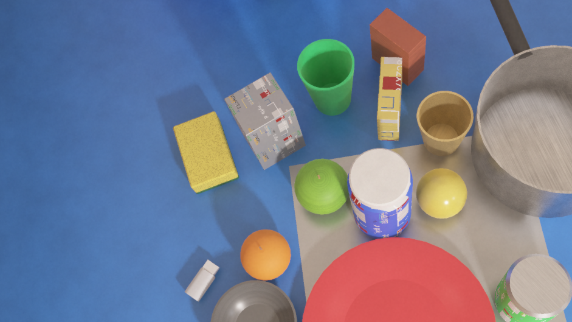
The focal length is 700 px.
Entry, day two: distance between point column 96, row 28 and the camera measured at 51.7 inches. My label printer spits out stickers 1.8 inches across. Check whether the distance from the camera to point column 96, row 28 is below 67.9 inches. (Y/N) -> Y.
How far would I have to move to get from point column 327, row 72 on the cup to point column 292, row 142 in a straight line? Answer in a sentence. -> The Euclidean distance from point column 327, row 72 on the cup to point column 292, row 142 measures 5.4 inches.
